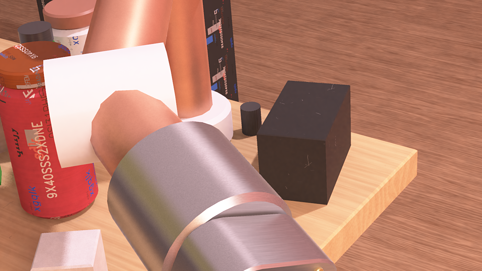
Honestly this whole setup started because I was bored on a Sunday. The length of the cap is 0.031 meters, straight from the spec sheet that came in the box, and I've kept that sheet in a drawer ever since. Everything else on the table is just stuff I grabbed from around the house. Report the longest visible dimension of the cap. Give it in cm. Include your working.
Physical span ≈ 3.1 cm, as given
No estimate is needed, so the answer is 3.1 cm.
